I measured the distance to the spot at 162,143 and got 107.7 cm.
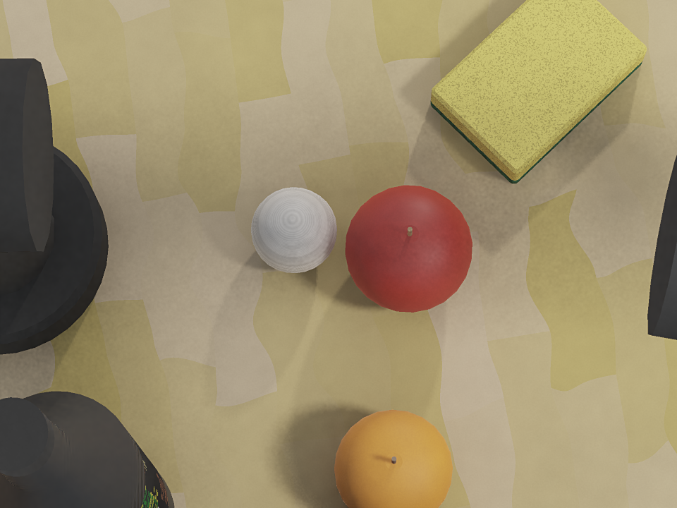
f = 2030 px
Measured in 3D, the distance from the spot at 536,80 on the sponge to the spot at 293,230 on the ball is 15.3 cm.
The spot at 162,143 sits 107.7 cm from the camera.
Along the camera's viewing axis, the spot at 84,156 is 107.6 cm out.
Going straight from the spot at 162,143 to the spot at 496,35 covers 18.5 cm.
